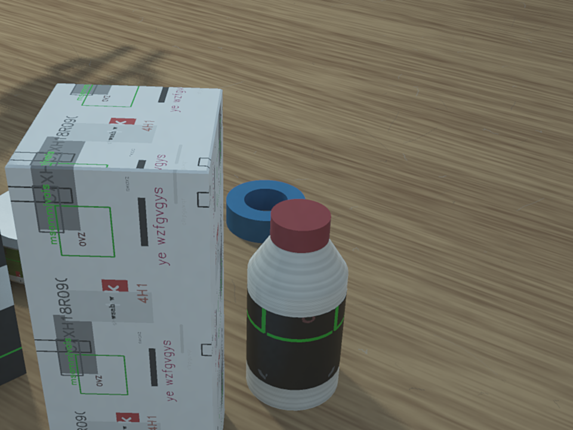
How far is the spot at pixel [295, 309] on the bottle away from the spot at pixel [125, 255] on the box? About 12.8 centimetres.
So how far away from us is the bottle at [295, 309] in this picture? Roughly 39 centimetres from the viewpoint.
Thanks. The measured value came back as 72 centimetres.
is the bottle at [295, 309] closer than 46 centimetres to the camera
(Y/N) N
